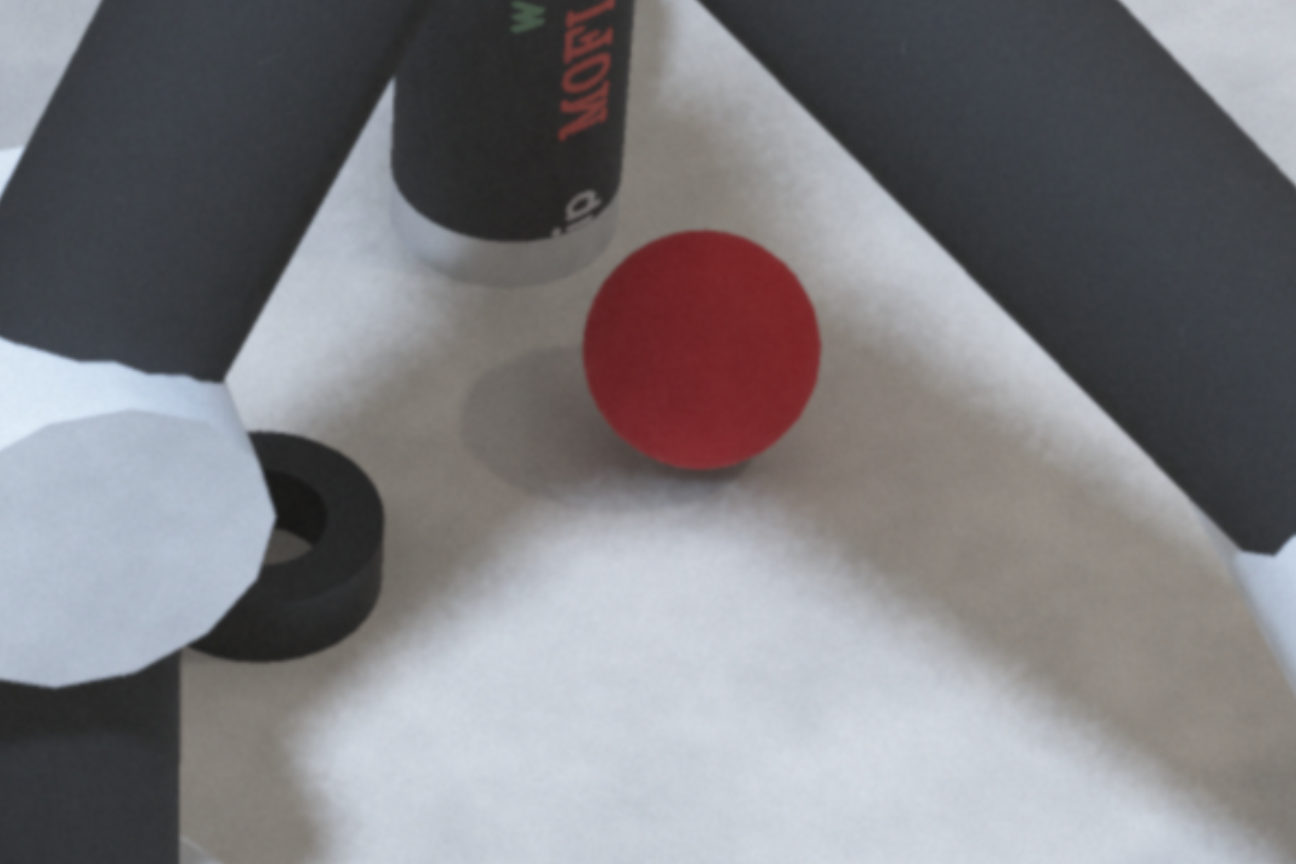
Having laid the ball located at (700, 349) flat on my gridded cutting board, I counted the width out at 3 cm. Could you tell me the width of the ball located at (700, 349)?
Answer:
3 cm
